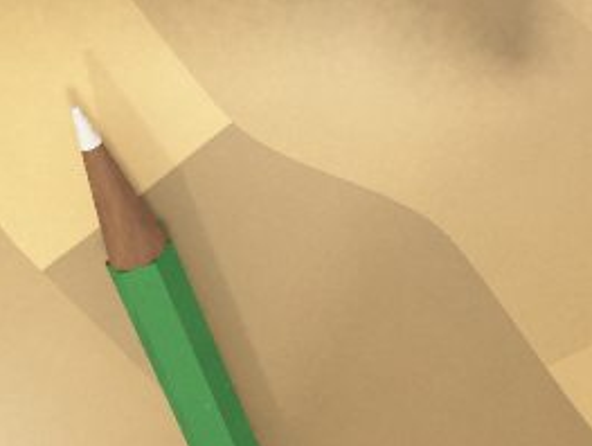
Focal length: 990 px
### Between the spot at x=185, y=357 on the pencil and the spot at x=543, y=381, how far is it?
6.3cm

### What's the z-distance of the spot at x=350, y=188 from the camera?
15.5cm

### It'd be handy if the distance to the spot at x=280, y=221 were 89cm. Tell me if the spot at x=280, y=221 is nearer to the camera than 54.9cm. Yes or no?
yes

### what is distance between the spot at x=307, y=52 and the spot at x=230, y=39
1.1cm

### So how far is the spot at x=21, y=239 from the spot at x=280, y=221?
4.1cm

